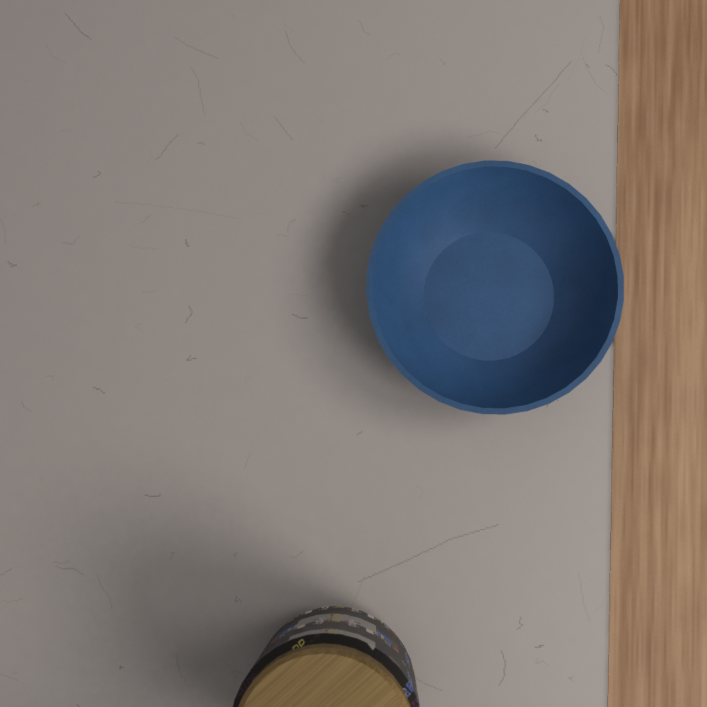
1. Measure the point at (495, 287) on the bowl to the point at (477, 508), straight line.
4.4 inches
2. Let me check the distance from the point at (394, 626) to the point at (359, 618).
1.7 inches
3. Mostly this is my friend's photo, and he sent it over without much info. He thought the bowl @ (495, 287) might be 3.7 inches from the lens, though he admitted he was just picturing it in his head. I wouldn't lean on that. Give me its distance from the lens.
22.4 inches
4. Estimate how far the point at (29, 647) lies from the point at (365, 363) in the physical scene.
8.7 inches
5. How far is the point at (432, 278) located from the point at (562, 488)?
4.9 inches
